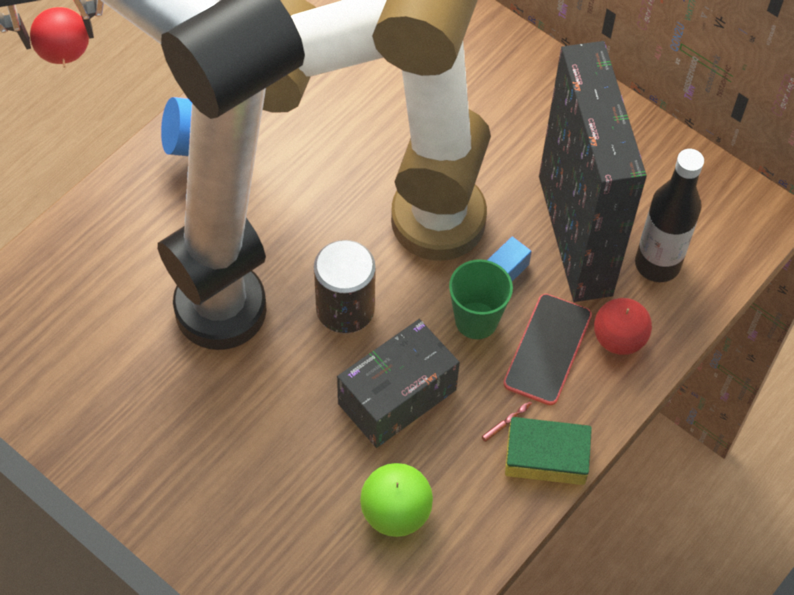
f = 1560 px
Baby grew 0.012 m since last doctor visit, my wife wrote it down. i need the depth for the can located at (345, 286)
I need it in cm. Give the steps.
Physical size ≈ 7.1 cm
Opposite edges: (315, 286), (374, 286)
Size in the image = 374 − 315 = 59 px
Distance from the camera = focal length × physical size ÷ size in the image = 1560 × 7.1 ÷ 59 = 187.7 cm
